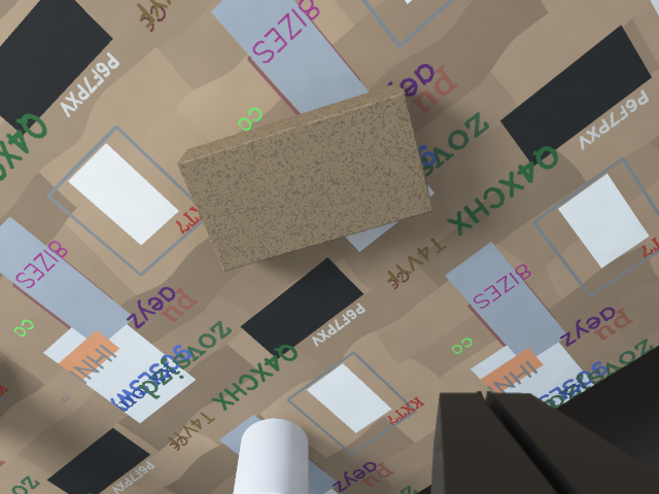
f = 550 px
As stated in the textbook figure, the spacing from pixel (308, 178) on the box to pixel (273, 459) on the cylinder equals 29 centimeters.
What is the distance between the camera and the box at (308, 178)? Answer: That's 43.7 centimeters.
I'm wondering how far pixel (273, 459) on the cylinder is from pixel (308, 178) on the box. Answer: I get 29 centimeters.
